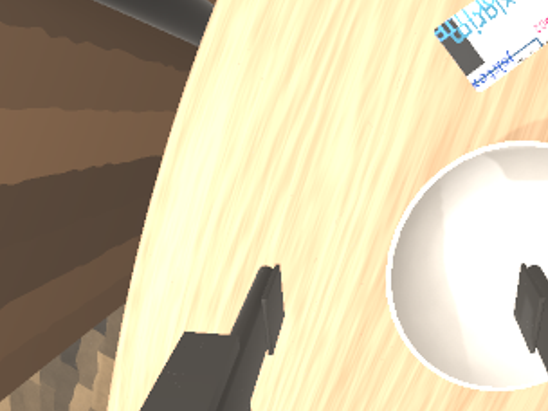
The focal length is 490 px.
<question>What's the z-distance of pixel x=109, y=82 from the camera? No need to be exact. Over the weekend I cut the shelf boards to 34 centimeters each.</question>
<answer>72 centimeters</answer>
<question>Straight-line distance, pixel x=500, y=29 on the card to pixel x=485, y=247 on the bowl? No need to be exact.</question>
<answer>15 centimeters</answer>
